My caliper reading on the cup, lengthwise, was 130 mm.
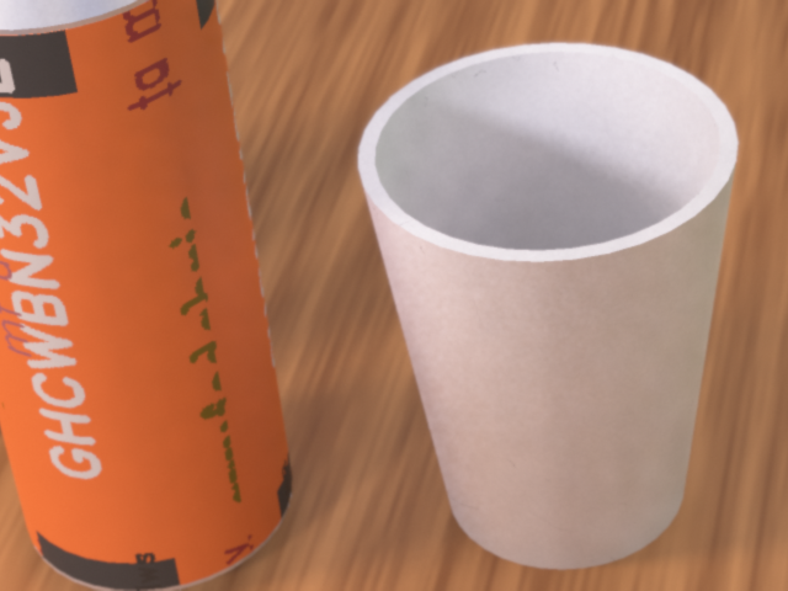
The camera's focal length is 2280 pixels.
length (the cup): 130 mm
